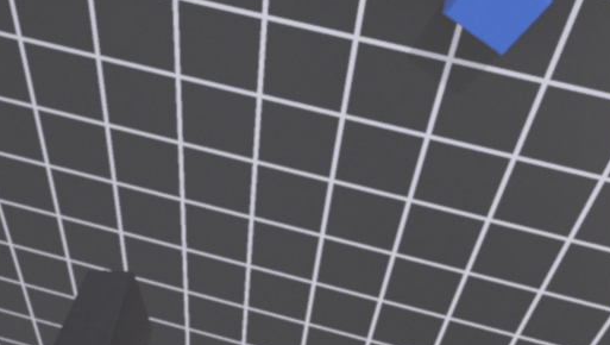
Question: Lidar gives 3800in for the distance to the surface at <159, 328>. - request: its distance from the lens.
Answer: About 18in, going by the photo. Is 3800in a typo?

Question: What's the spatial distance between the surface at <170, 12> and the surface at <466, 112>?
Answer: Approx. 6in.

